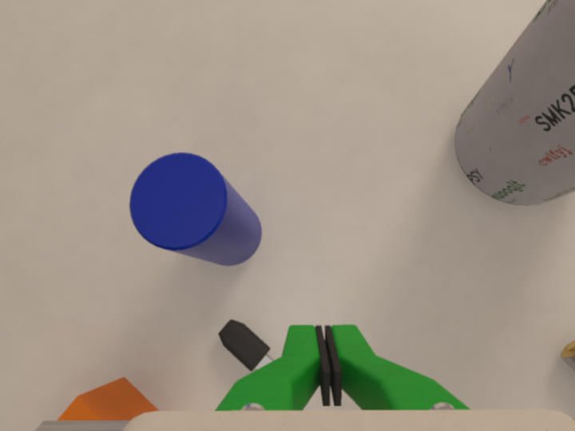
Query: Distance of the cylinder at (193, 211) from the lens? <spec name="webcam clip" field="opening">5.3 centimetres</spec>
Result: 14.5 centimetres
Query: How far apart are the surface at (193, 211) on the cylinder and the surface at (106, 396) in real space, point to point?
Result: 10.8 centimetres
